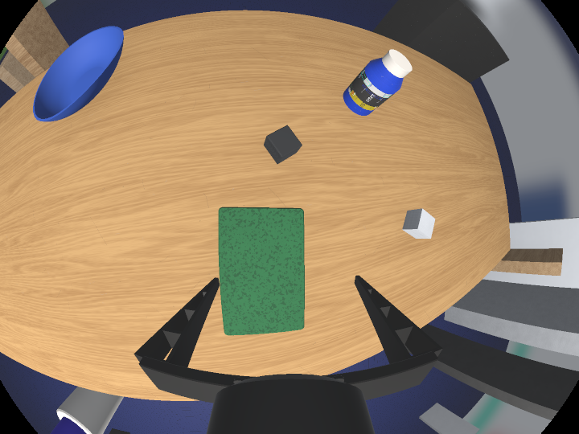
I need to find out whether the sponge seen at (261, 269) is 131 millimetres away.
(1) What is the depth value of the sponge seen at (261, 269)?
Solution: 159 millimetres
